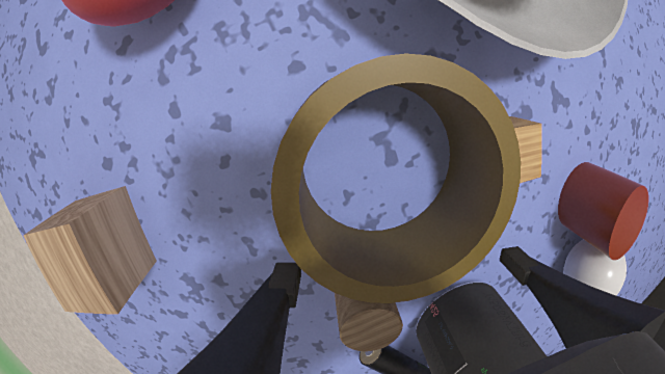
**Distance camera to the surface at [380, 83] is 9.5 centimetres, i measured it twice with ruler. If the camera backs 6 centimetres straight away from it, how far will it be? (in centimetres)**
Going by the figure you gave, it's 15.5 centimetres.

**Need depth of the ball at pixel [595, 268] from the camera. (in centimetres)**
15.7 centimetres.

